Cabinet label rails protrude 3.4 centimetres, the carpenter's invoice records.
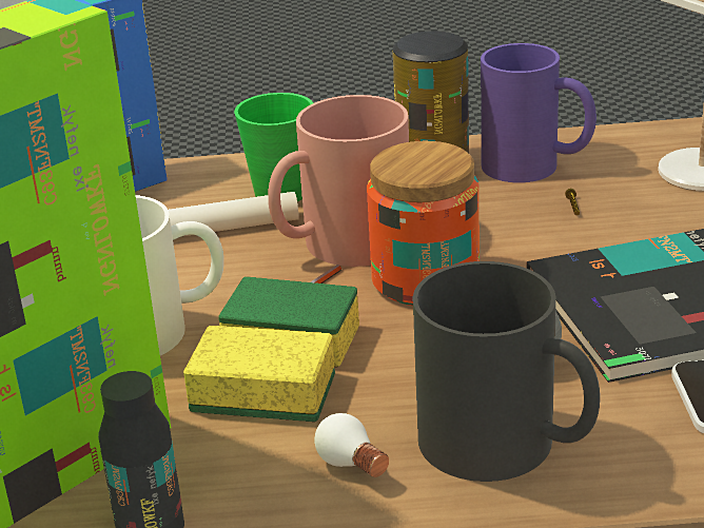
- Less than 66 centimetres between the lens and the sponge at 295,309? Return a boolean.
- false
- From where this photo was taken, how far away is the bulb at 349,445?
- 85.4 centimetres
